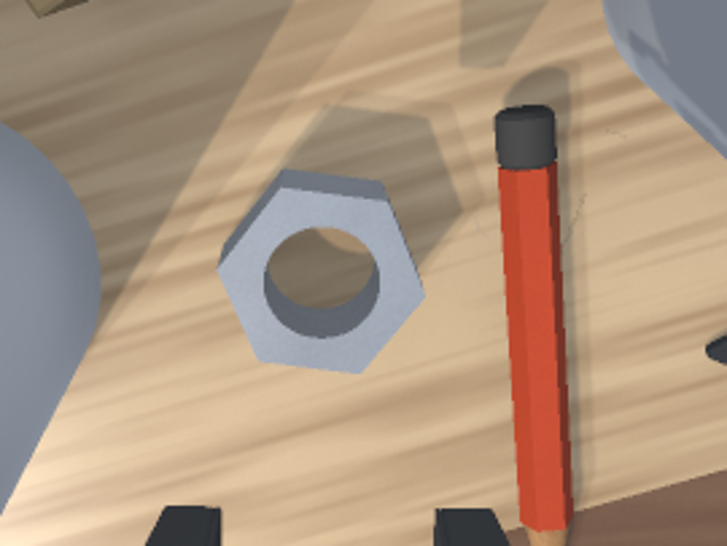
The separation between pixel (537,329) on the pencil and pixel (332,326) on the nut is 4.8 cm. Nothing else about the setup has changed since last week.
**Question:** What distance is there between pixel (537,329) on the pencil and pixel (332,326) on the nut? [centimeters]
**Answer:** 4.8 cm.

